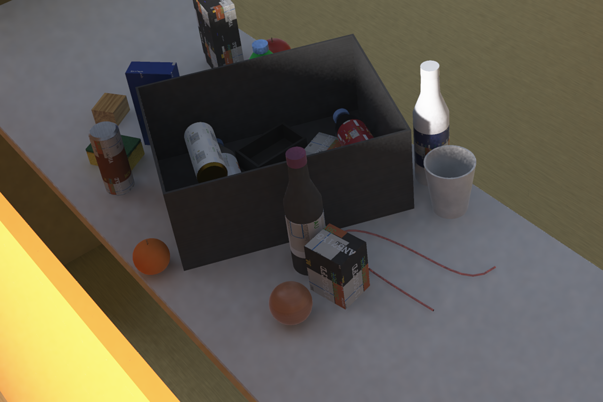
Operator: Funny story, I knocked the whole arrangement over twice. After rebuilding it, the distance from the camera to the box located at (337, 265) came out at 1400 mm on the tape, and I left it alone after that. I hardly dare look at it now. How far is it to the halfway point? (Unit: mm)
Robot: 700
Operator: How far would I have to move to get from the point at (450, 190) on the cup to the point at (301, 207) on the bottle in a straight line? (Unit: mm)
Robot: 253
